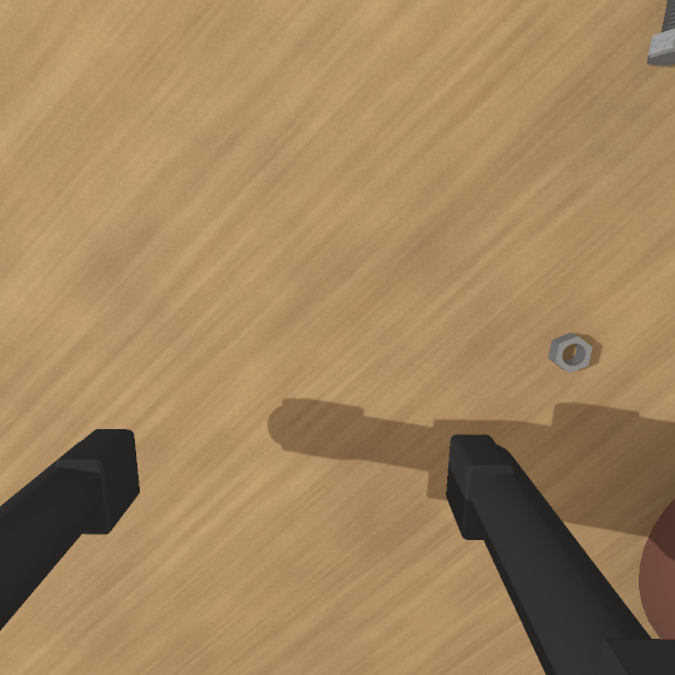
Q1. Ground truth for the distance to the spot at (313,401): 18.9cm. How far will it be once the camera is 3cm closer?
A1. 15.9cm

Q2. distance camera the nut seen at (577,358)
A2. 18cm

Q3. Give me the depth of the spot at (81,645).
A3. 21.7cm

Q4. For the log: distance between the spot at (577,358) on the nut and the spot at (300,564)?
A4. 15.1cm

